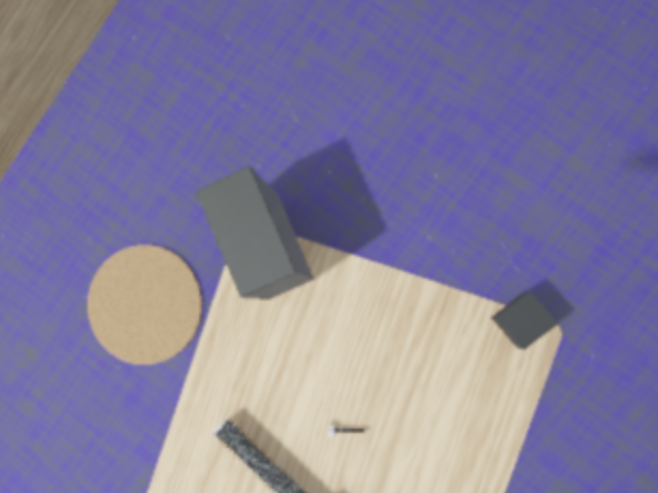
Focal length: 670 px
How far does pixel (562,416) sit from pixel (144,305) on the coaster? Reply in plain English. Around 30.7 centimeters, point to point.
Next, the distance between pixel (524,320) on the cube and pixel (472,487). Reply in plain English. Somewhere around 12.3 centimeters.
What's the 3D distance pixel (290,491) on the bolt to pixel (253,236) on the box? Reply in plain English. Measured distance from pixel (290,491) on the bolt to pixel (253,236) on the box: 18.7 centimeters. The stated value is 18.7 centimeters.
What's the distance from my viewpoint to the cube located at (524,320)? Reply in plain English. 45 centimeters from the camera.
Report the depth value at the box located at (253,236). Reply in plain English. The camera is 39.7 centimeters from the box located at (253,236).
